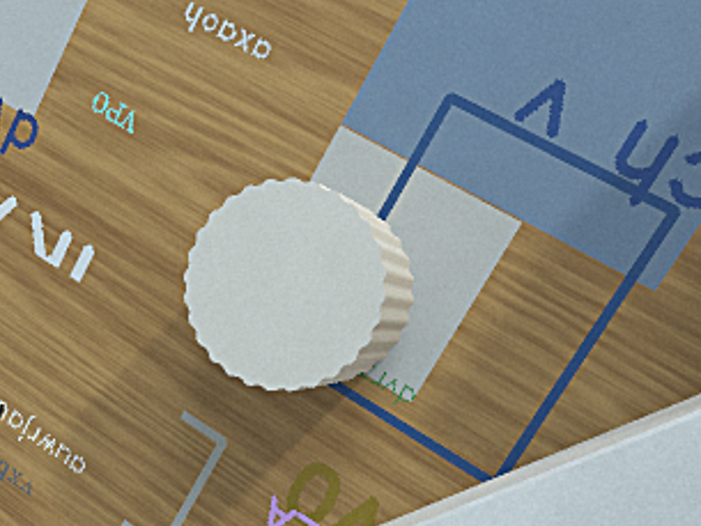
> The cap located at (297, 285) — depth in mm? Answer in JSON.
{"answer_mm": 173}
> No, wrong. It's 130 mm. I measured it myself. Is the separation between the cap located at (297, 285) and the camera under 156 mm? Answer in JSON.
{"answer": true}
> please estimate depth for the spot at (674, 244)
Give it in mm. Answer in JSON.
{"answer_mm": 140}
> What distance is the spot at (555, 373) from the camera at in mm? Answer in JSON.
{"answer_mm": 143}
